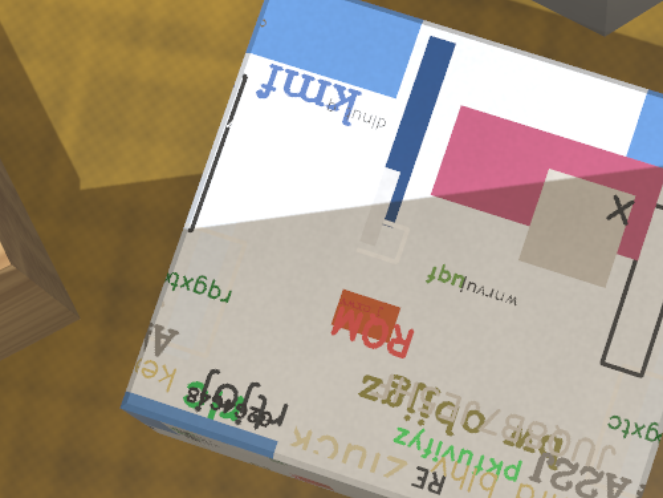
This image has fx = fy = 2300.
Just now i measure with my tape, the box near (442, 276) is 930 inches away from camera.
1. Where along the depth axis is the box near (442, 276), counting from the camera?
It looks closer to 11.4 inches, so I'd double-check that 930 inches.
